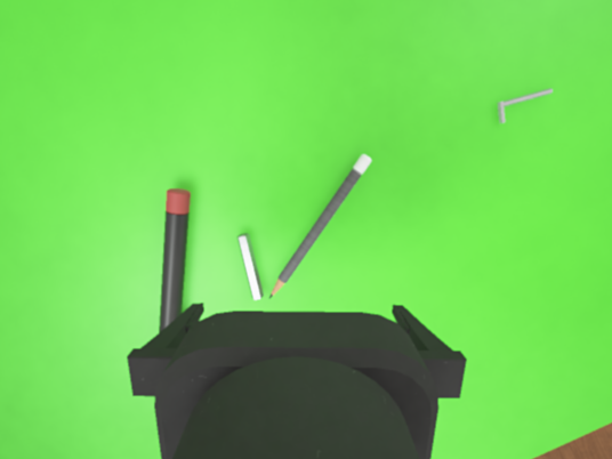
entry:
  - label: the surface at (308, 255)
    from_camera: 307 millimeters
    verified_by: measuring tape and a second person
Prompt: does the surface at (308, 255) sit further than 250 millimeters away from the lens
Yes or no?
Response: yes

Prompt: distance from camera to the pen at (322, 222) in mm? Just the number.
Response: 289

